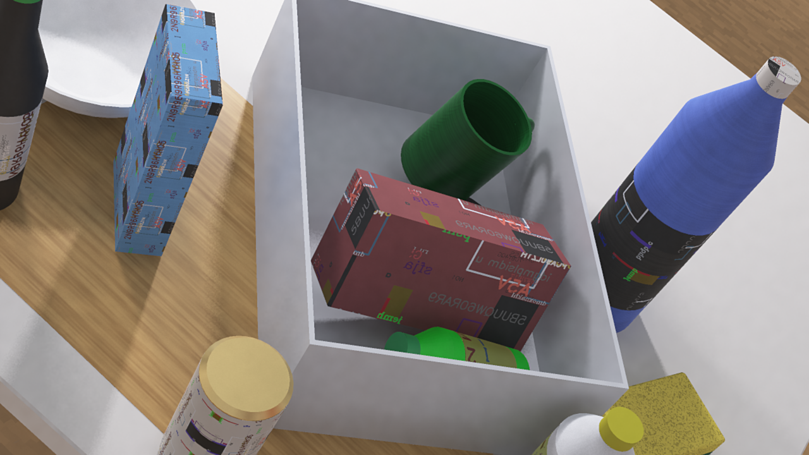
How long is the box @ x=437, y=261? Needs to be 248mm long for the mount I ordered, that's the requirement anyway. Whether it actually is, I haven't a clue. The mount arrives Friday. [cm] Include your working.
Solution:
Depth ≈ 104.8 cm
Edge pixels: (325, 231), (550, 300)
Span in the image = √((550 − 325)² + (300 − 231)²) = 235 px
Focal length ≈ 1270 px
True span = depth × span in the image ÷ focal length = 104.8 × 235 ÷ 1270 = 19.4 cm
